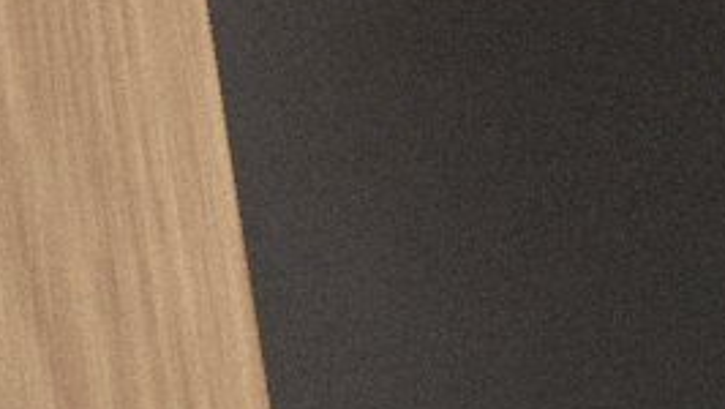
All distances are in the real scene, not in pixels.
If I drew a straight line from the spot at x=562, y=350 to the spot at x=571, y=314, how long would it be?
28 mm
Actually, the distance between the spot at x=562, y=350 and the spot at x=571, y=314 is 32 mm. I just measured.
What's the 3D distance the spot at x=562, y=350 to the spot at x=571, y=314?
32 mm
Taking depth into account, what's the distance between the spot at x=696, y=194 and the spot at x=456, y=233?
283 mm
